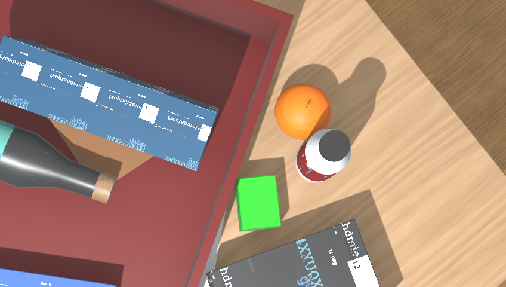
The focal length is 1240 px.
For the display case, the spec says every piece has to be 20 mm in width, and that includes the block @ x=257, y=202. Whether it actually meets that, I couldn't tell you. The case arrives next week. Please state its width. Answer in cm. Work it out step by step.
Distance from the camera: about 130.3 cm
Opposite edges: (236, 205), (278, 200)
Apparent size = sqrt((278 - 236)^2 + (205 - 200)^2) = 42 px
Real size = distance from the camera * apparent size / focal length = 130.3 * 42 / 1240 = 4.4 cm
